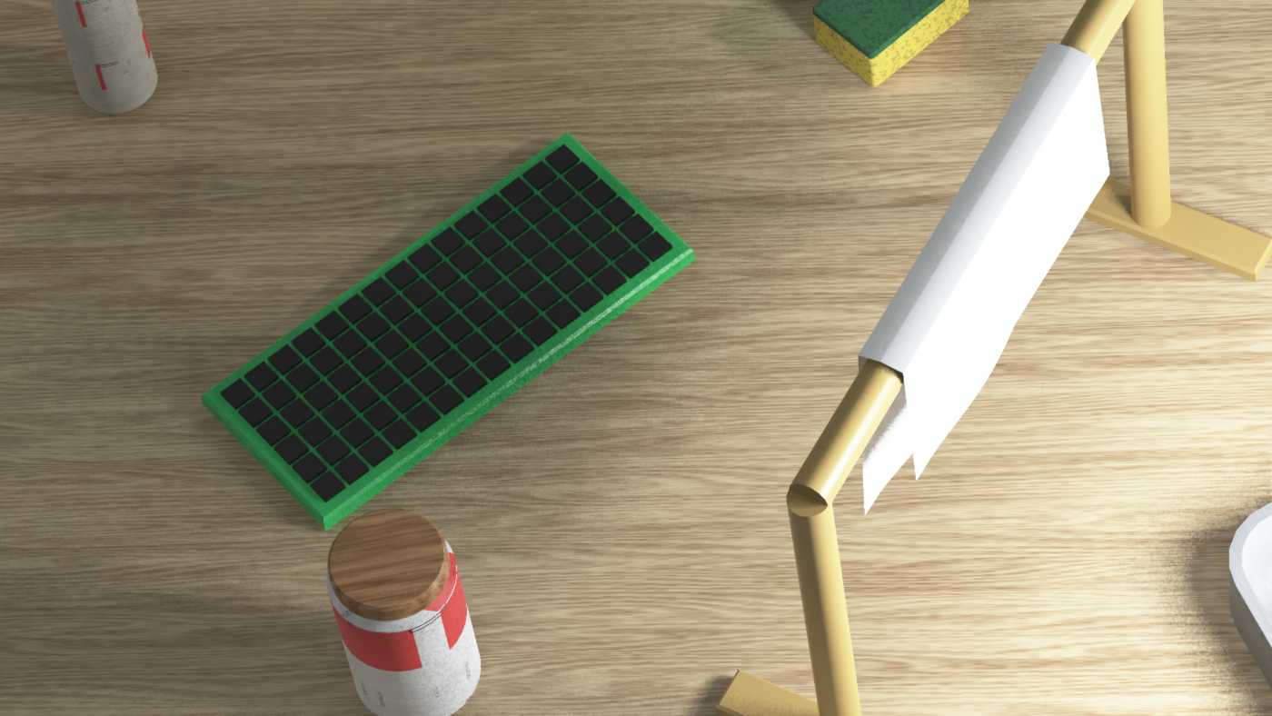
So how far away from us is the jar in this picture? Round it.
317 centimeters
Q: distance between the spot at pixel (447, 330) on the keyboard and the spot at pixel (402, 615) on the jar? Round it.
30 centimeters
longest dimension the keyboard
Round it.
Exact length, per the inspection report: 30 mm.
30 mm can't be right. It looks like about 30 centimeters.
